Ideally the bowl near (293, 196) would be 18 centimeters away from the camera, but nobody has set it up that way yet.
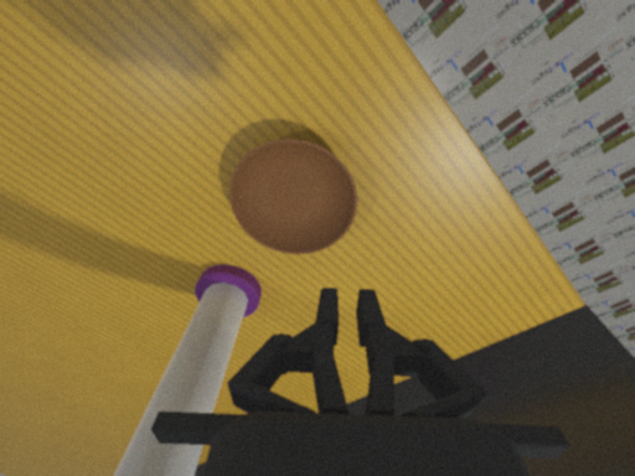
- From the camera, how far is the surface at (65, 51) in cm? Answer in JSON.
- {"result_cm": 27.2}
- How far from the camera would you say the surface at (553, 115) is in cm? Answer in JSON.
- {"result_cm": 102}
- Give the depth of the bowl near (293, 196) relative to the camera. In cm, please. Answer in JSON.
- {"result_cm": 33.7}
